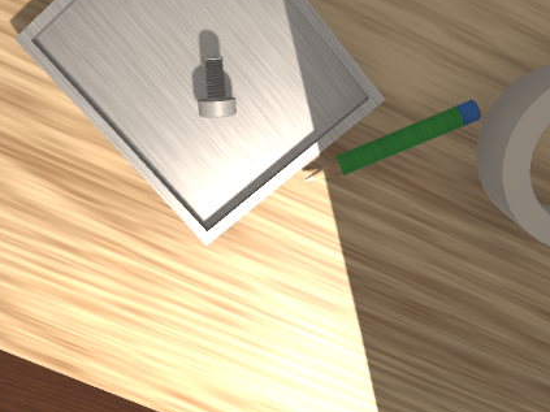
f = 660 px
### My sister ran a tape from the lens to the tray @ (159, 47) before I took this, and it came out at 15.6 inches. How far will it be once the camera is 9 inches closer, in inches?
6.6

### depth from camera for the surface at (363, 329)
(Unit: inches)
17.9

